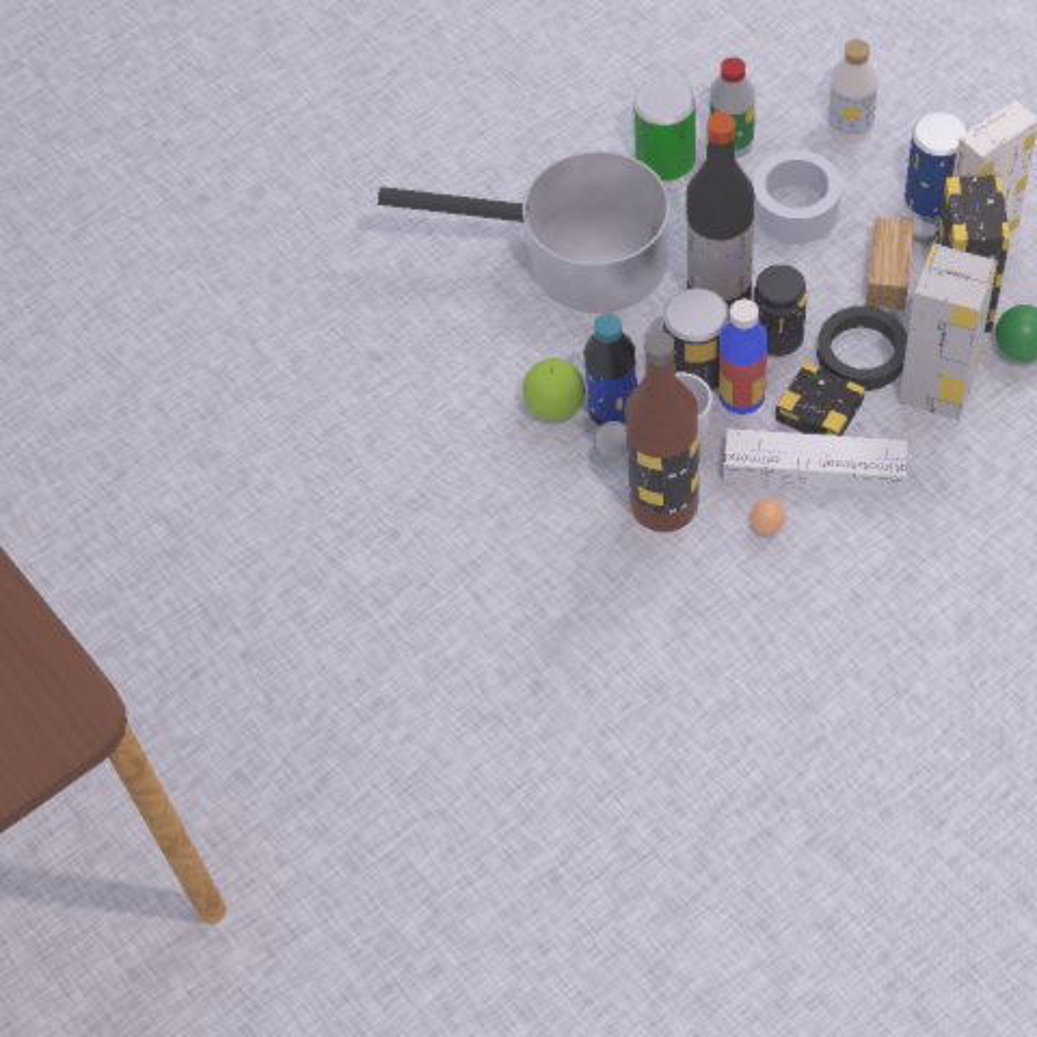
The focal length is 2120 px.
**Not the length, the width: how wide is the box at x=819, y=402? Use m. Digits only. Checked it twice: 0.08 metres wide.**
0.08

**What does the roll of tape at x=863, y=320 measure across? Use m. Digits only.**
0.11

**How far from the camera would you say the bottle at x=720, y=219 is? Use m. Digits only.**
2.42

